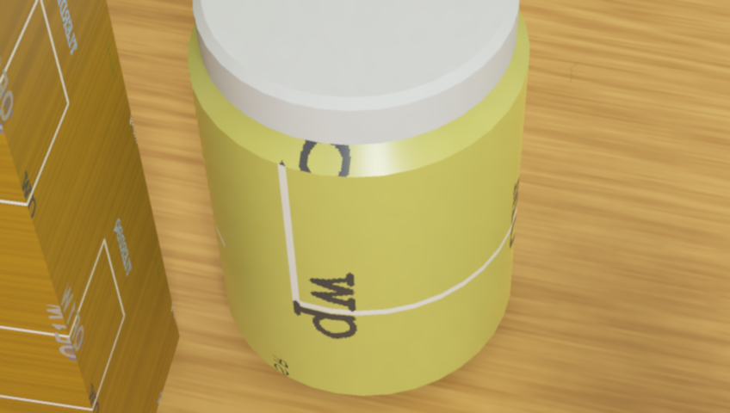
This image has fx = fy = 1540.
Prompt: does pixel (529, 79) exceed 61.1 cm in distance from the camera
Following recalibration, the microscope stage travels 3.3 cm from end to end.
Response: No.

